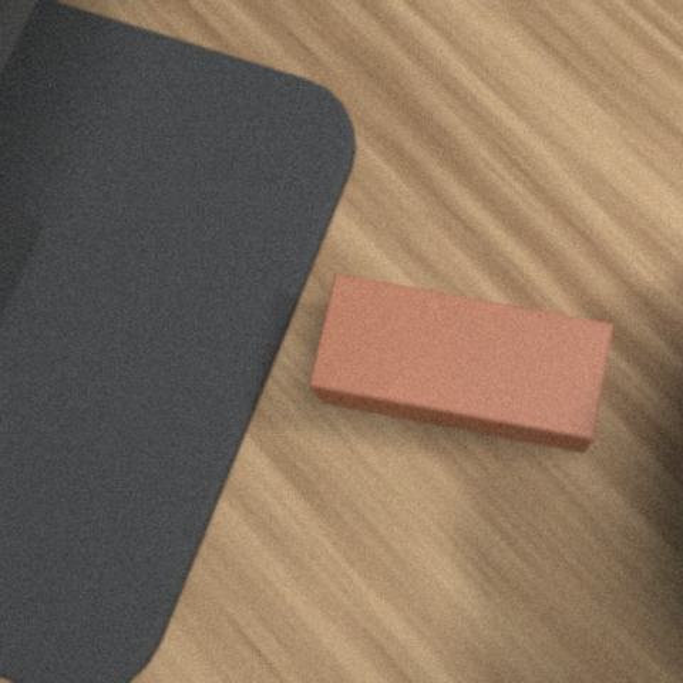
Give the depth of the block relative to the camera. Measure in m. 0.307 meters
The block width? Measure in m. 0.042 meters
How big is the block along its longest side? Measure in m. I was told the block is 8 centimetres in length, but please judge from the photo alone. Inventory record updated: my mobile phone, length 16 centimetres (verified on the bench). 0.088 meters
